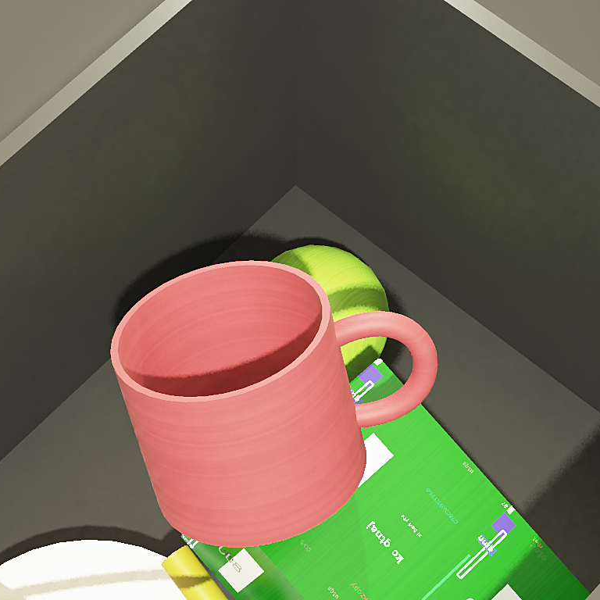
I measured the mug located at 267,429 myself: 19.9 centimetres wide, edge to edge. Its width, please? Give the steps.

Physical size ~ 19.9 cm (from the question)
Answer: 19.9 cm
